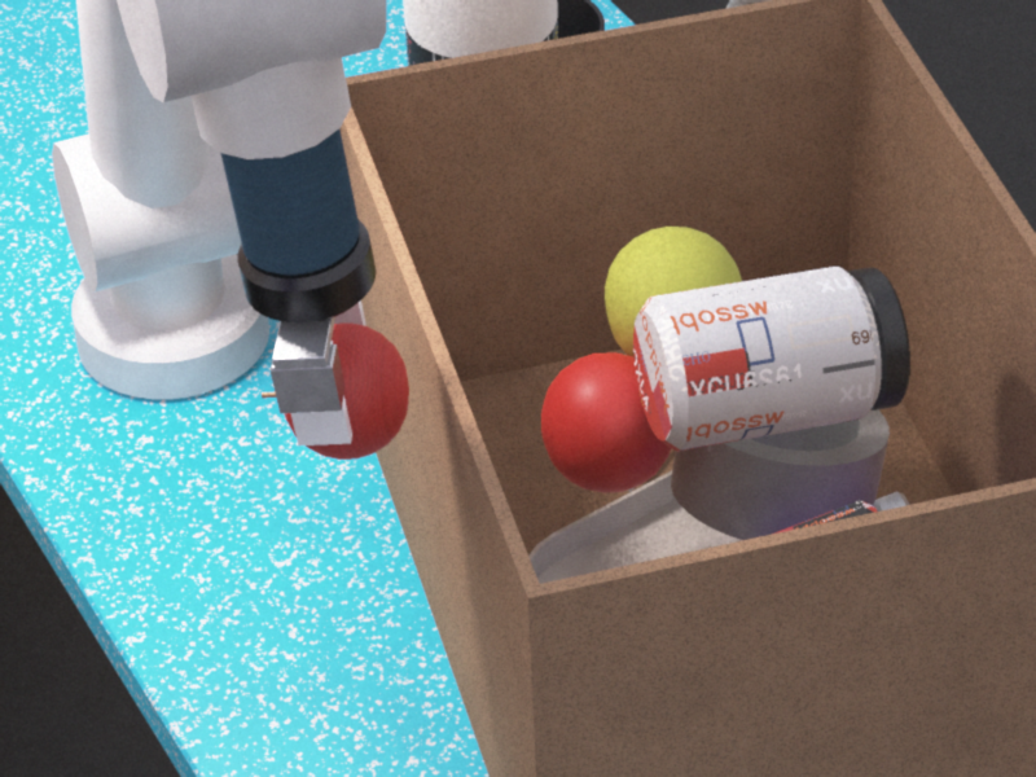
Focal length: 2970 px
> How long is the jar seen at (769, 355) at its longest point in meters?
0.13
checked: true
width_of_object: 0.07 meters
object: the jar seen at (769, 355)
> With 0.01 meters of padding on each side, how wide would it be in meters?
0.09
